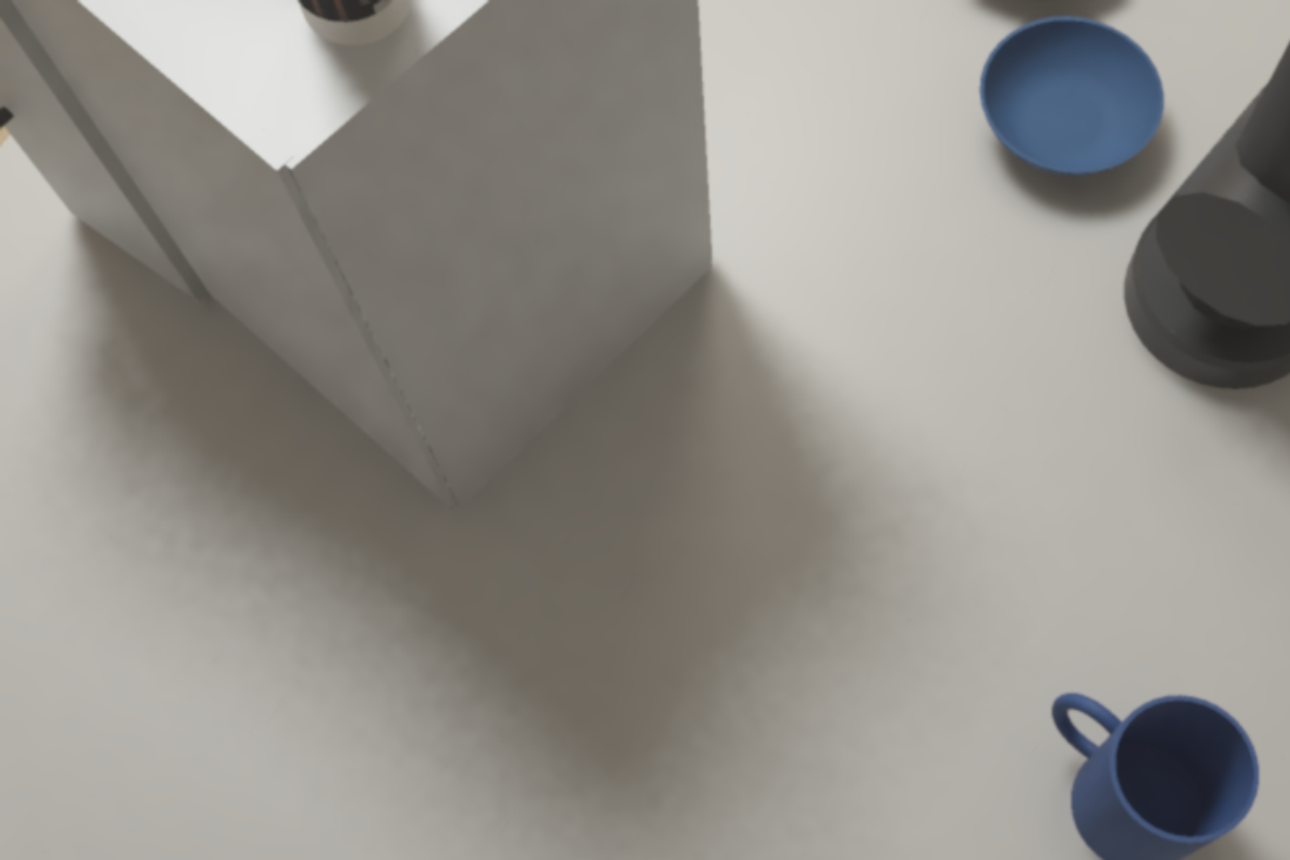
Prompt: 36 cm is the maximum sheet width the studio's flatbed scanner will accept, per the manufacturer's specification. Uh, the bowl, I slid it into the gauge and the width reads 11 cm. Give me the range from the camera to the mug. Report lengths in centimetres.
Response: ~82 cm

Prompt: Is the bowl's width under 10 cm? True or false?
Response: false

